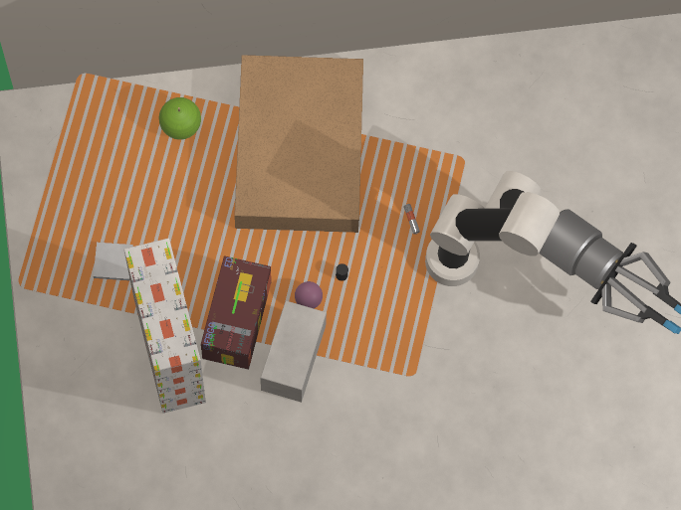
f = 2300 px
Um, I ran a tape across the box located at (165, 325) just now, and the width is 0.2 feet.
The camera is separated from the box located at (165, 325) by 9.6 feet.
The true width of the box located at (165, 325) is 0.2 feet.
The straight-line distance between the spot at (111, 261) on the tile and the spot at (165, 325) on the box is 0.9 feet.
